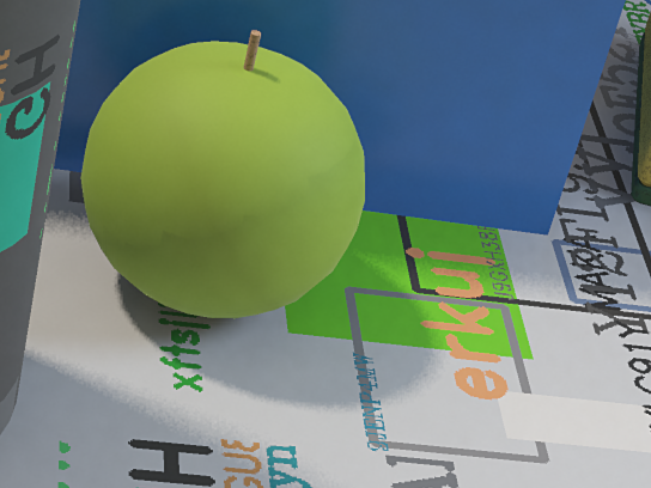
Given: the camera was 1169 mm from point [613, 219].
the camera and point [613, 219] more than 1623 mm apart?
Nope.

